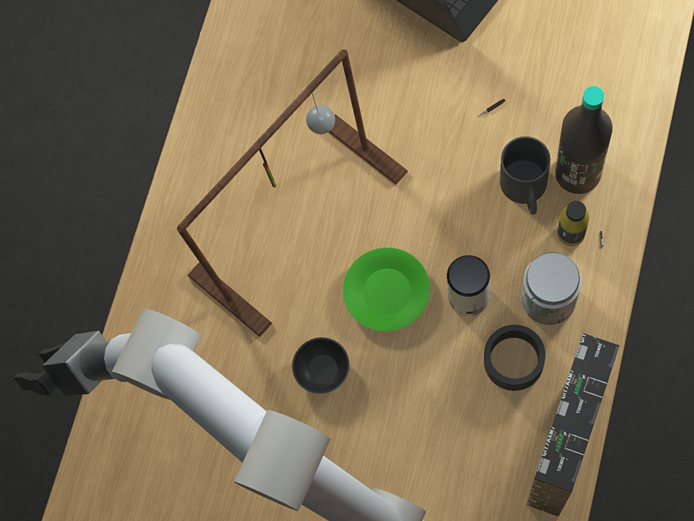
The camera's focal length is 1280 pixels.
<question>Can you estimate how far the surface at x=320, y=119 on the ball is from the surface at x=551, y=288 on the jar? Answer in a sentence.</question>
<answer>I get 0.43 meters.</answer>
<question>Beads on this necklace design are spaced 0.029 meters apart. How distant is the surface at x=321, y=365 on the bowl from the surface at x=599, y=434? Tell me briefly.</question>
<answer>Straight line: 0.45 meters.</answer>
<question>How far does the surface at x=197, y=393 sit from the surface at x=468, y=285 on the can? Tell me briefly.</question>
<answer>About 0.57 meters, straight-line.</answer>
